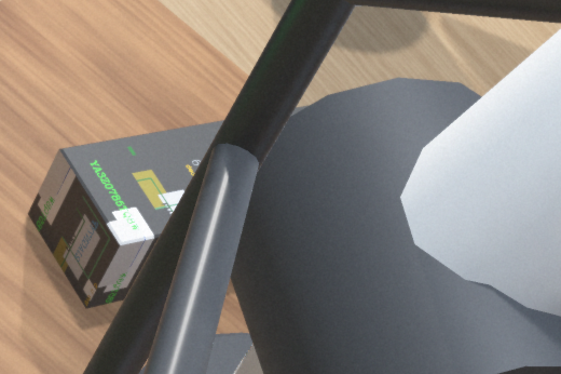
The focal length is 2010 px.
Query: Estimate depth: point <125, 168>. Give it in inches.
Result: 28 inches.
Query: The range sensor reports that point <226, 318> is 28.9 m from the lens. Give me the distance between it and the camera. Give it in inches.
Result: About 28.9 inches, going by the photo. Is 28.9 m a typo?
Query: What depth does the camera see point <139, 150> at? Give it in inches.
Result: 28.4 inches.
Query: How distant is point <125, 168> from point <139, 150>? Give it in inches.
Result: 0.5 inches.
